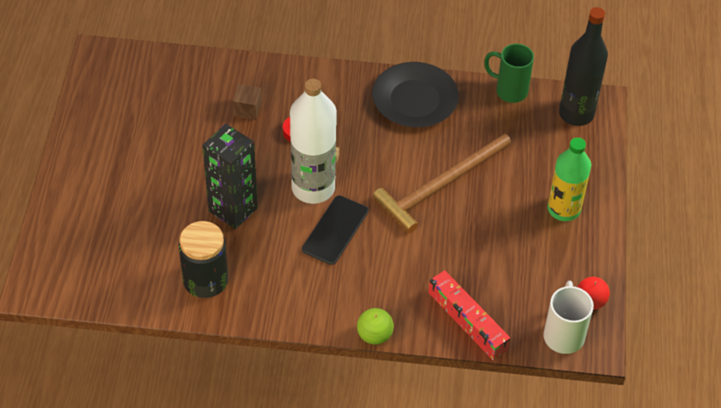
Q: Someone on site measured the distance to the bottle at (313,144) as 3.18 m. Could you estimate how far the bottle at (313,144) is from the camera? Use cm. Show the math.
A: Depth = 318.0 cm, as given
No estimate is needed, so the answer is 318.0 cm.
